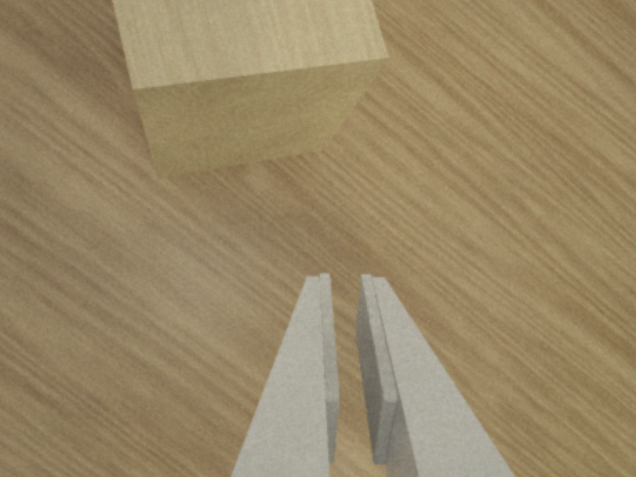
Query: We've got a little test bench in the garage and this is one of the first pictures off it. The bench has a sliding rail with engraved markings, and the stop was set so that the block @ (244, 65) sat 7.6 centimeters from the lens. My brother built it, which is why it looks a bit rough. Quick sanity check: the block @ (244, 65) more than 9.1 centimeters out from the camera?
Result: no
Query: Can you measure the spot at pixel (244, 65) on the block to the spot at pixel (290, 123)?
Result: roughly 2.6 centimeters
